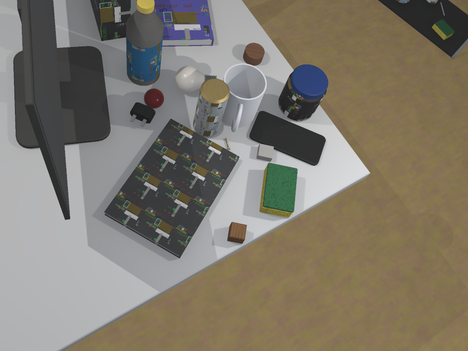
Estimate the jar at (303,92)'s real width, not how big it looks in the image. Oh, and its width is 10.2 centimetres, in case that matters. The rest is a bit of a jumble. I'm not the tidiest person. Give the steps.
True size = 10.2 cm (your figure)
No estimate is needed, so the answer is 10.2 cm.
